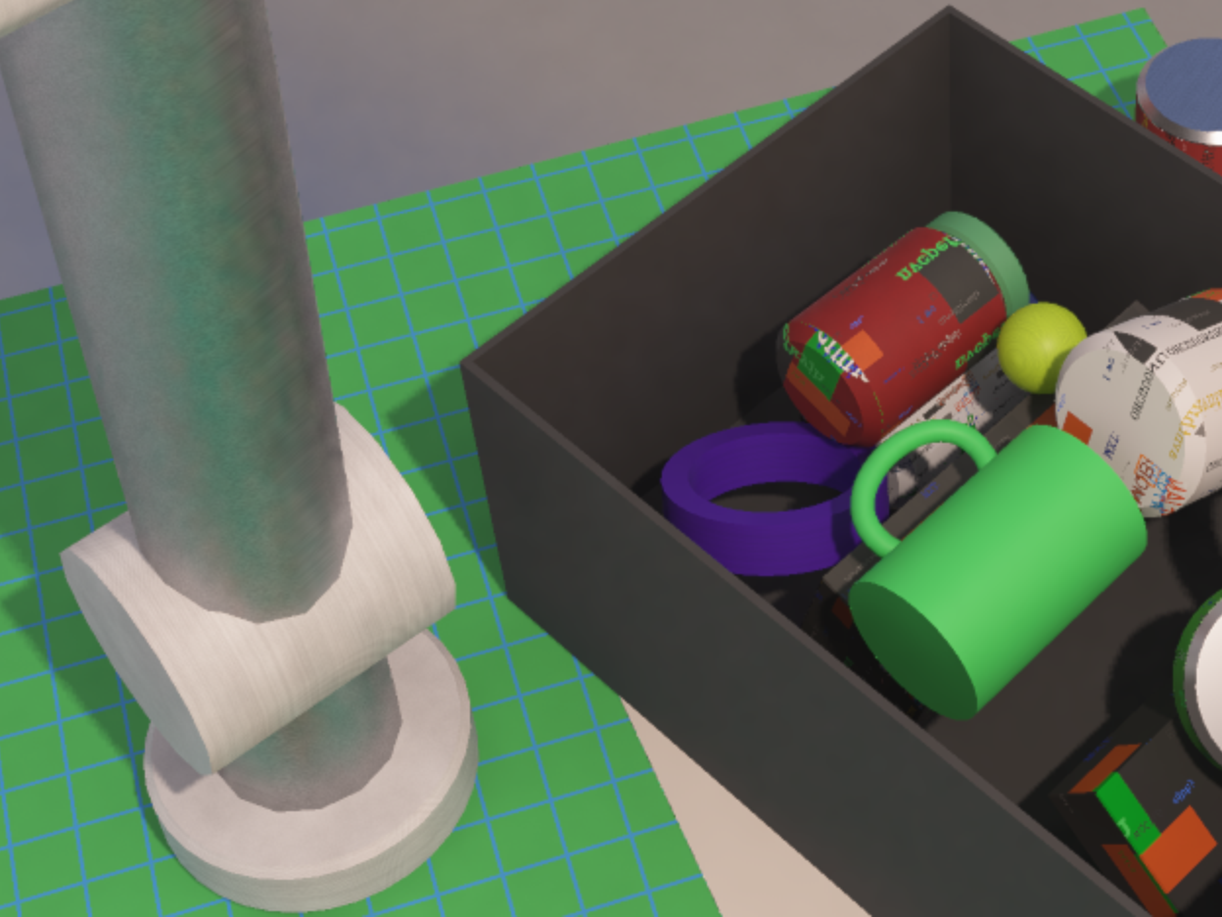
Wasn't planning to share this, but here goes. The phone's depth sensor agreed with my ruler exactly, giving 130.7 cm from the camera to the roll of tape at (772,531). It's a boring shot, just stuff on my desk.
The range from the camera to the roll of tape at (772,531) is 130.7 cm.
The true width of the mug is 13.2 cm.
